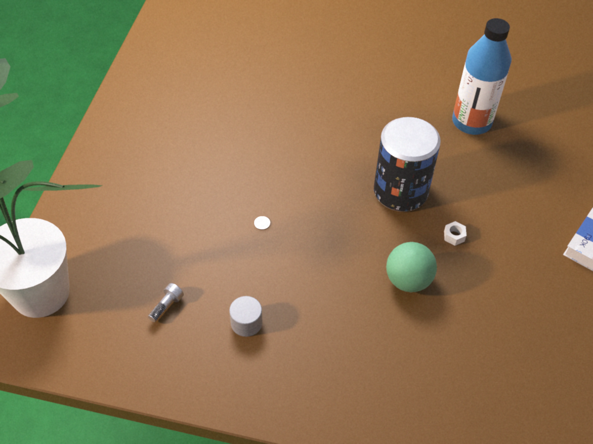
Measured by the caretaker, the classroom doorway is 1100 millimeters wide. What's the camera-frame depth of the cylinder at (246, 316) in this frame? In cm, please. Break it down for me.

Real size ≈ 3.6 cm
Opposite edges: (230, 317), (261, 315)
Size in pixels = √((261 - 230)² + (317 - 315)²) = 31 px
Focal length ≈ 810 px
Distance from the camera = focal length × real size / size in pixels = 810 × 3.6 / 31 = 94.1 cm
